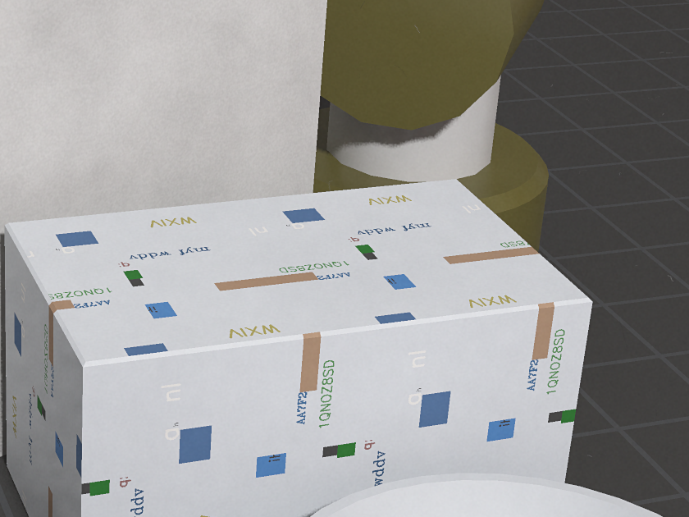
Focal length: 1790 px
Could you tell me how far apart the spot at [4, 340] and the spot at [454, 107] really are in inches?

6.3 in

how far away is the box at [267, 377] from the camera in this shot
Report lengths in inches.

15.5 in

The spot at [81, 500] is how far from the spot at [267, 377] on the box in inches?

1.9 in

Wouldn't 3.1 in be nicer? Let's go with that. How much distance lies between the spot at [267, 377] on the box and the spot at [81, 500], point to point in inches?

1.9 in

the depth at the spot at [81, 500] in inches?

15.3 in

